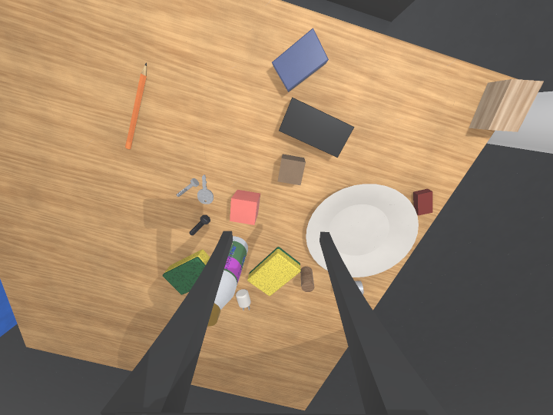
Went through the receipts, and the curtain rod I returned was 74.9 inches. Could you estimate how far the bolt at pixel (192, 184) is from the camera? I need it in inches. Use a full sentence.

The range from the camera to the bolt at pixel (192, 184) is 13.5 inches.

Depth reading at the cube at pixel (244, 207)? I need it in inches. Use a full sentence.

The camera sees the cube at pixel (244, 207) at a depth of 12.8 inches.

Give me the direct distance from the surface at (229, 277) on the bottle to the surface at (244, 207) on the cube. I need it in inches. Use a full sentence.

The surface at (229, 277) on the bottle and the surface at (244, 207) on the cube are 4.2 inches apart.

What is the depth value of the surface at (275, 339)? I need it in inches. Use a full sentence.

In camera coordinates, the surface at (275, 339) has a depth of 20.1 inches.

